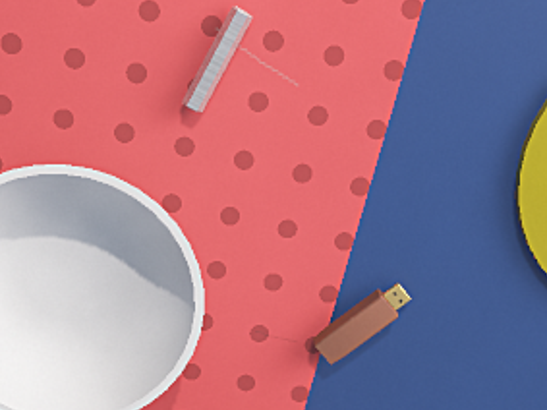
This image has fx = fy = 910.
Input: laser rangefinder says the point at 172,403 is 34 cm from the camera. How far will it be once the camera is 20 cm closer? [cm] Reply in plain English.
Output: Going by the figure you gave, it's 14 cm.
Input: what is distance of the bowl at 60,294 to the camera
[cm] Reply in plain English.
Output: That's 32 cm.
